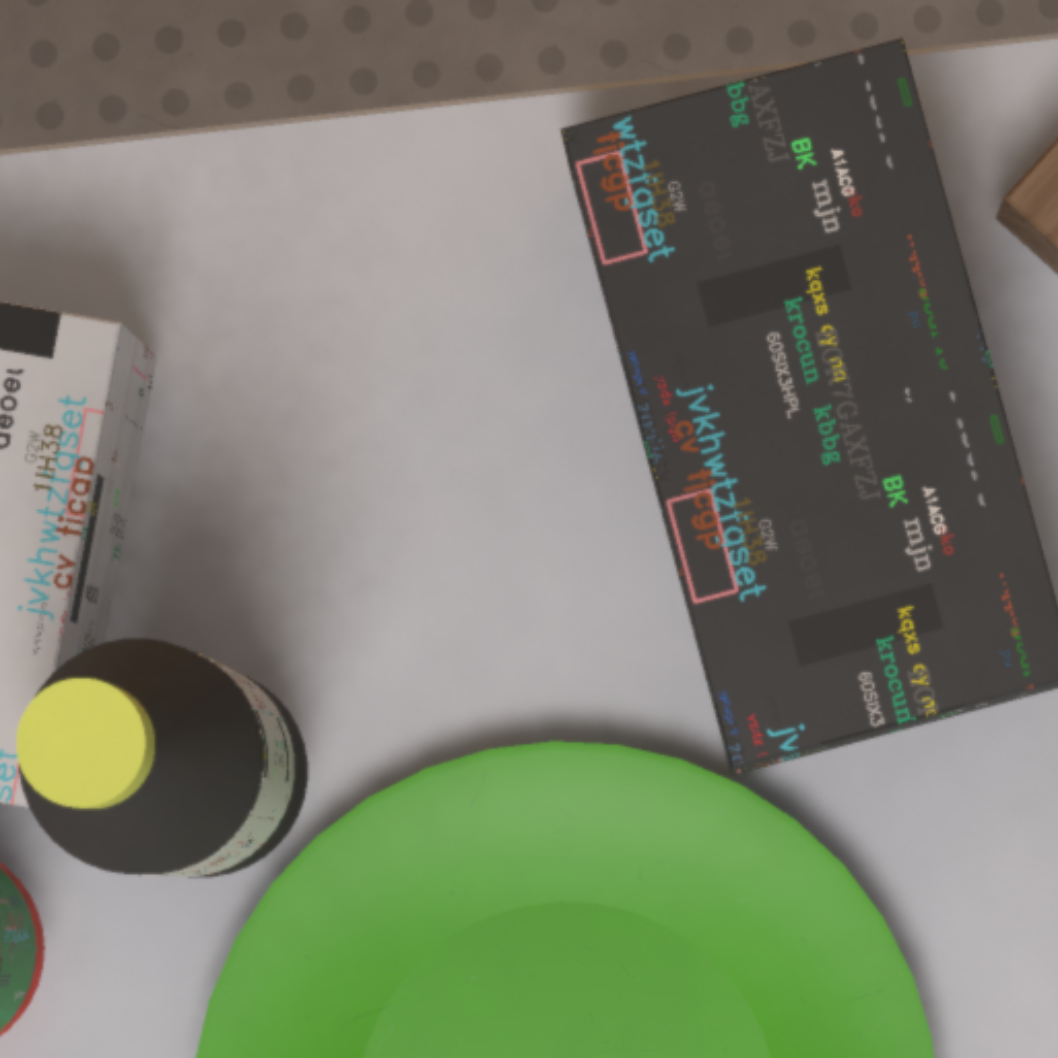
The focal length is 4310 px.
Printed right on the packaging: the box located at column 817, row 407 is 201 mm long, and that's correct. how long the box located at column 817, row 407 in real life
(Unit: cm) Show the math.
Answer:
Physical size ~ 20.1 cm (as stated)
So the length is 20.1 cm.
